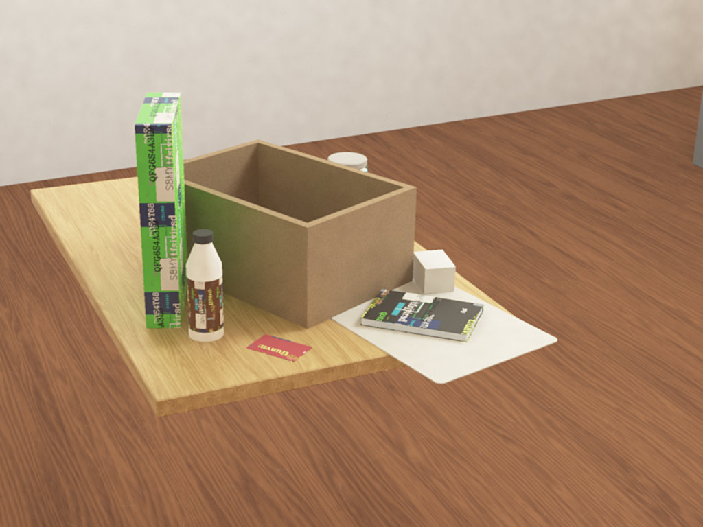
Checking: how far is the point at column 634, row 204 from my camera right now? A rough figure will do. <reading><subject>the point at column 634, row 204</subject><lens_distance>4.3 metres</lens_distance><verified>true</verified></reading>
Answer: 4.3 metres
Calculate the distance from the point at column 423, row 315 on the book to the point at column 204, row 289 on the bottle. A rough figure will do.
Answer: 0.3 metres
